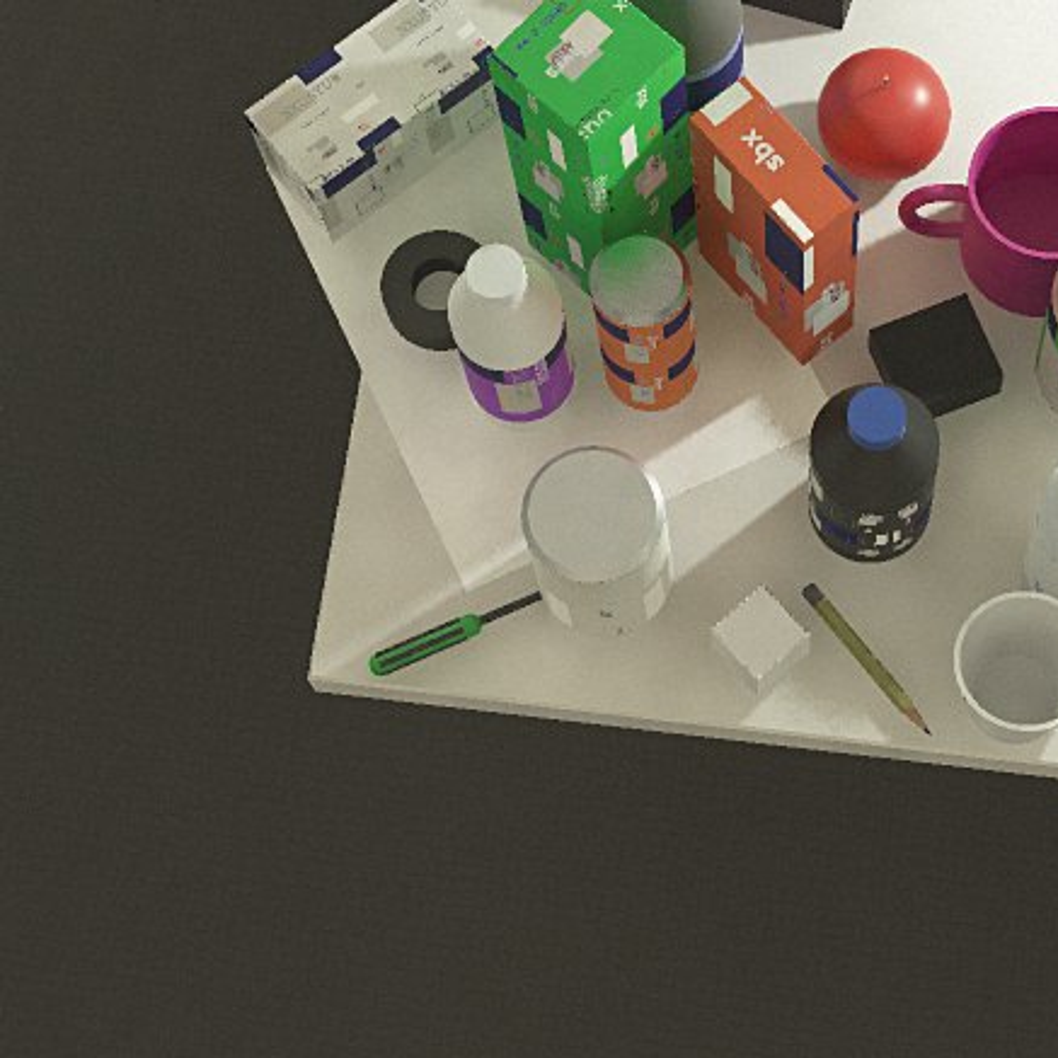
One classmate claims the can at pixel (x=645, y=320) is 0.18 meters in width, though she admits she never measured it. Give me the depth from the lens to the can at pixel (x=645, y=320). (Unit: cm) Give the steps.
Actual size ~ 5.1 cm
Edges: (597, 326), (694, 317)
Apparent size = sqrt((694 - 597)**2 + (326 - 317)**2) = 97 px
Focal length ~ 2760 px
Depth = focal length * actual size / apparent size = 2760 * 5.1 / 97 = 145.1 cm
